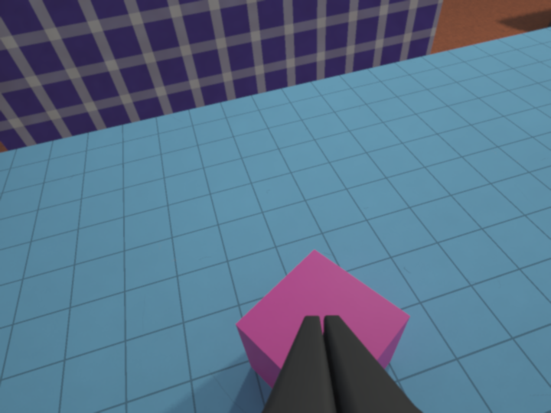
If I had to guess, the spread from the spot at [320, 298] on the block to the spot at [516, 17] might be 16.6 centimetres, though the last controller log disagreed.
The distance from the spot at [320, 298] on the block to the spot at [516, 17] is 227.9 centimetres.
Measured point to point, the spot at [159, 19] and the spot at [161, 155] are 36.2 centimetres apart.
